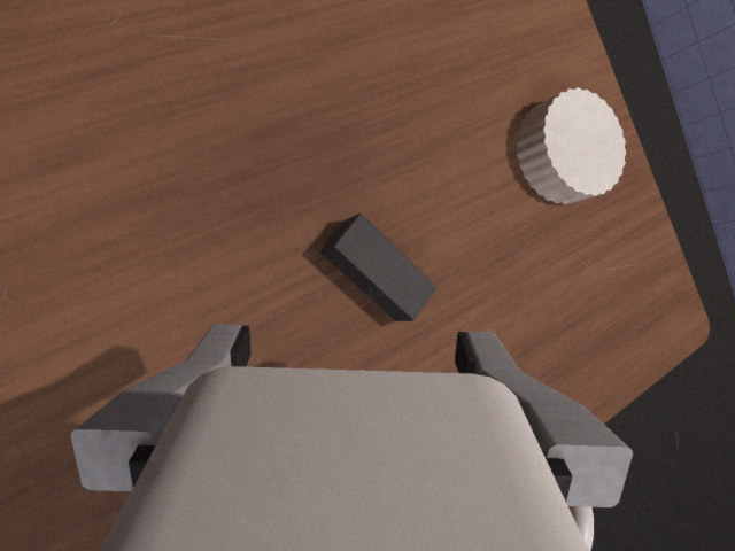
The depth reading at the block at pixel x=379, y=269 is 224 mm.
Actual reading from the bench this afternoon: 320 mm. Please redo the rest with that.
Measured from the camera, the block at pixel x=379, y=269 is 320 mm away.
